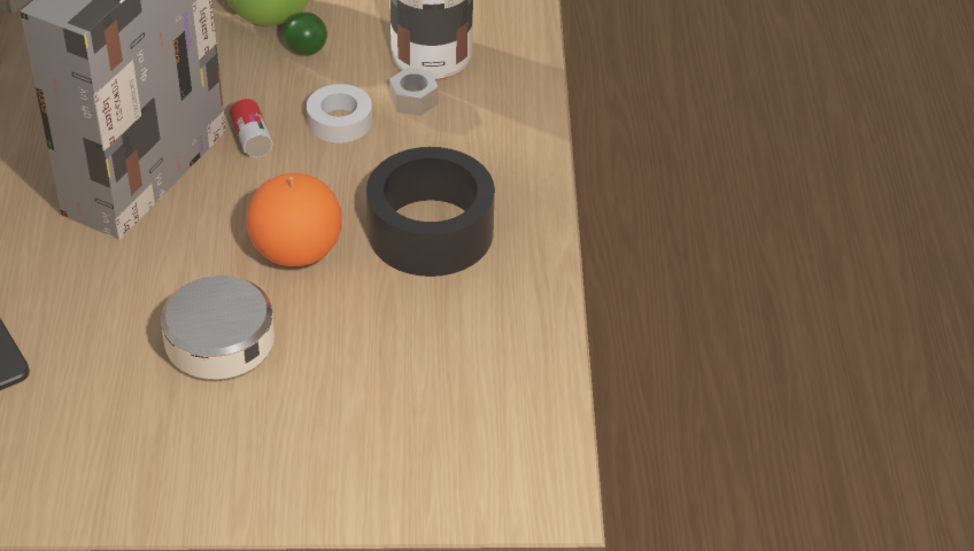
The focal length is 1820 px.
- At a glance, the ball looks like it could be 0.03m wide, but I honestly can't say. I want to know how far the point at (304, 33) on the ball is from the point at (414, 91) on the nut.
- 0.11m
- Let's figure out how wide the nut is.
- 0.04m
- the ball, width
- 0.04m
